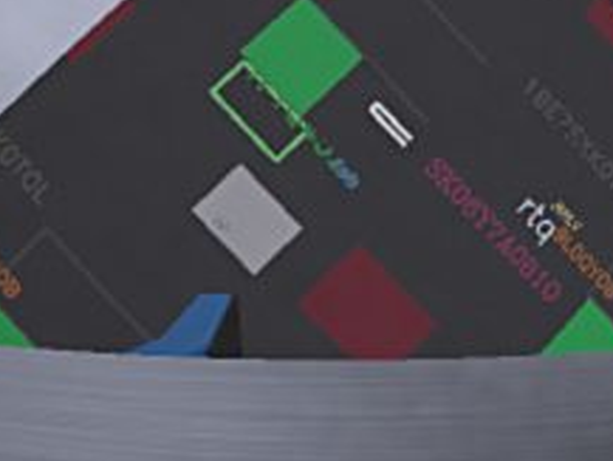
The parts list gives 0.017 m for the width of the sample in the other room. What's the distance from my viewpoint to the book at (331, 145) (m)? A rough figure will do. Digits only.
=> 0.17
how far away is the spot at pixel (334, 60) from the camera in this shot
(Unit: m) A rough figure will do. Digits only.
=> 0.17
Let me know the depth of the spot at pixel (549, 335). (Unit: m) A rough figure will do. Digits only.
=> 0.18
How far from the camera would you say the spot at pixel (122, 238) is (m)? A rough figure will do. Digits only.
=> 0.17
